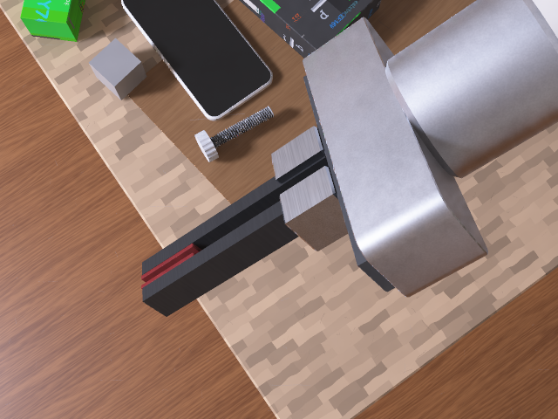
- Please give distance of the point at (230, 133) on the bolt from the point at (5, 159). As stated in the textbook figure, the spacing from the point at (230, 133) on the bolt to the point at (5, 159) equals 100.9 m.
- About 100.9 centimetres, going by the photo. Is 100.9 m a typo?
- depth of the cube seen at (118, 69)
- 68.4 centimetres
